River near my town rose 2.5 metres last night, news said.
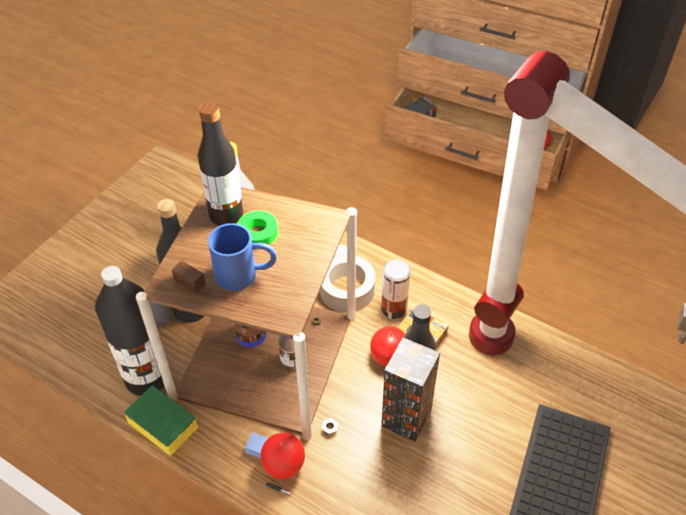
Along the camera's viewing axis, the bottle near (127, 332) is 1.37 metres out.
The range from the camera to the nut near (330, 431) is 1.45 metres.
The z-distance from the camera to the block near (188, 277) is 1.27 metres.
